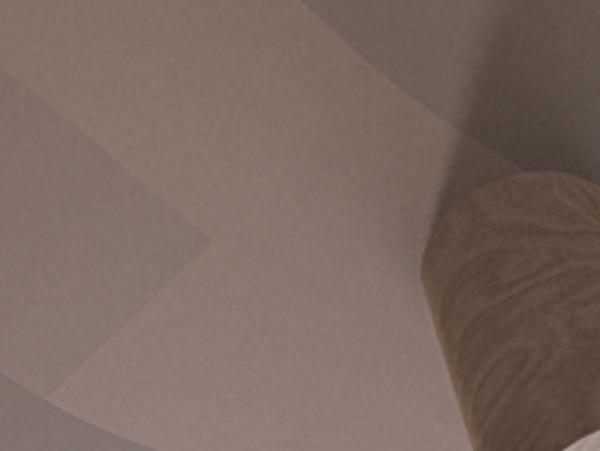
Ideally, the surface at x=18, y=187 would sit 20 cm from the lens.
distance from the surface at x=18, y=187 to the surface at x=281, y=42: 4.8 cm
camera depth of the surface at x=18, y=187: 16.5 cm
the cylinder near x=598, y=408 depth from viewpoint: 12.6 cm
